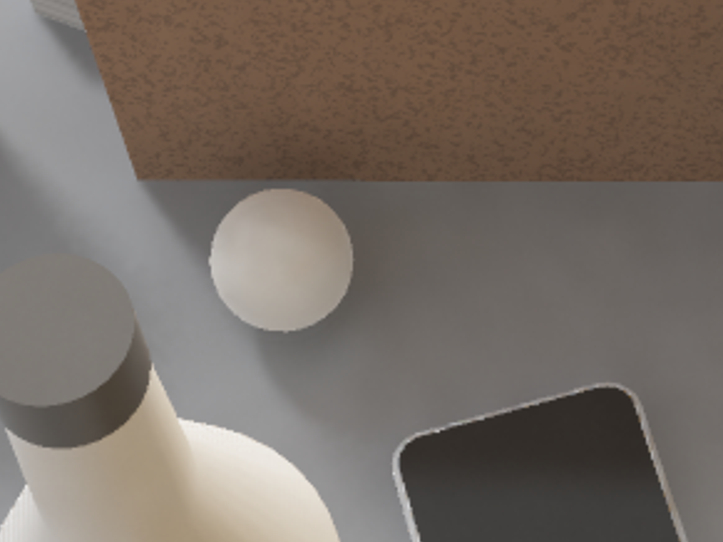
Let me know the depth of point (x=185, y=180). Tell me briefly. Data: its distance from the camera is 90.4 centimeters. According to the information above, 90.4 centimeters.
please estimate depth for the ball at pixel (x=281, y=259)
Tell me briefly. Depth: 84.4 centimeters.
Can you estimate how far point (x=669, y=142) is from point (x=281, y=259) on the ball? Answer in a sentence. It comes to 11.4 centimeters.
